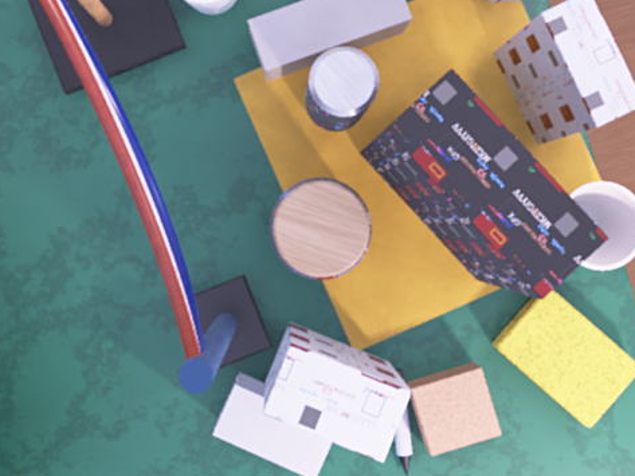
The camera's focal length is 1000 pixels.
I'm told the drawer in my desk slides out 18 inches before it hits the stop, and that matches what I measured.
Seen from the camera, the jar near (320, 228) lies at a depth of 29.7 inches.
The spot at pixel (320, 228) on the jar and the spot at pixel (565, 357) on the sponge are 10.2 inches apart.
